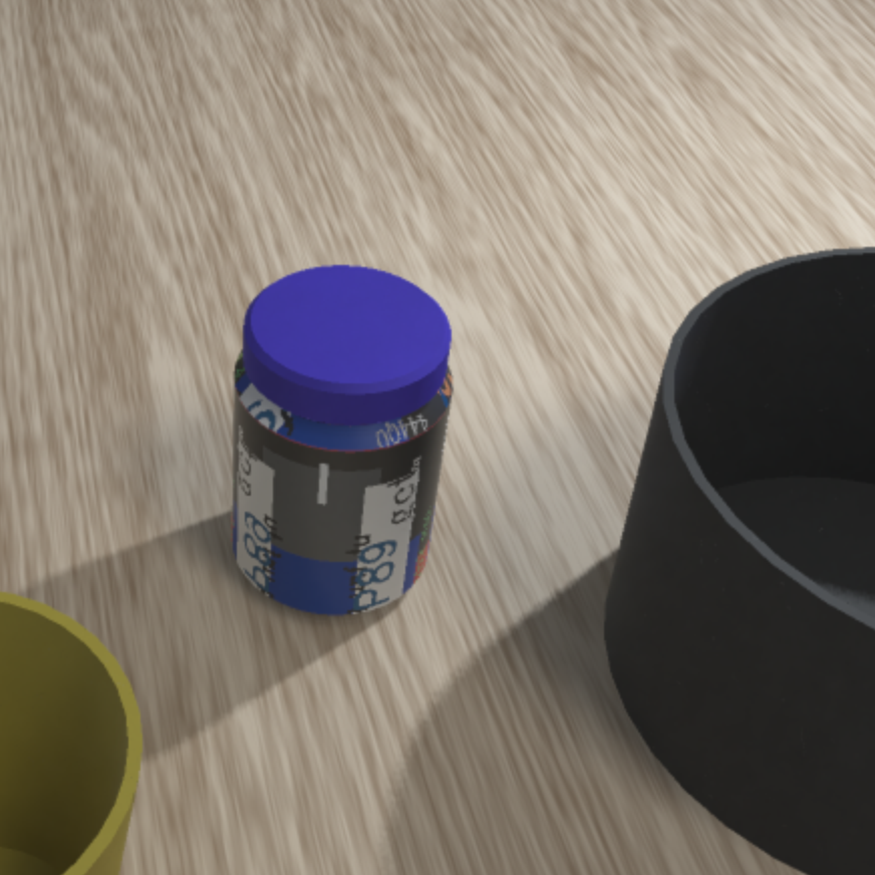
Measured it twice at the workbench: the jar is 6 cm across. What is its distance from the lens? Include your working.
Physical size ≈ 6.0 cm (from the question)
Opposite edges: (233, 439), (444, 439)
Size in the image = 444 - 233 = 211 px
Focal length ≈ 1370 px
Depth = focal length × physical size / size in the image = 1370 × 6.0 / 211 = 39.0 cm
